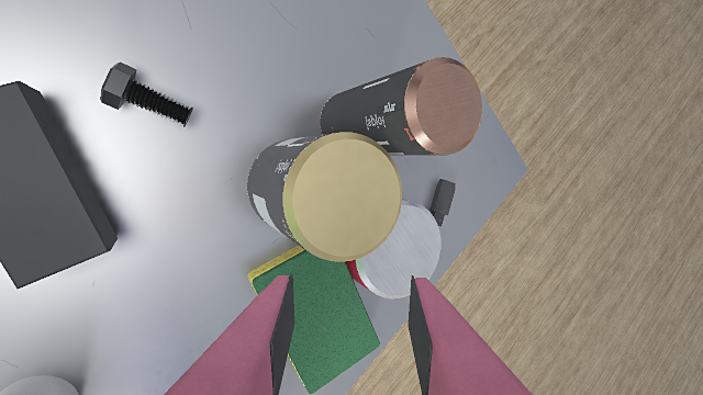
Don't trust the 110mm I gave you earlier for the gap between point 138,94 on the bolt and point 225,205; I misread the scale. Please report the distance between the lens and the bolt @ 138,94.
250mm
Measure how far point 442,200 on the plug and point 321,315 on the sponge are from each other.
156mm
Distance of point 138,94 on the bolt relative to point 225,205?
95mm
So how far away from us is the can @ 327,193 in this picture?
212mm
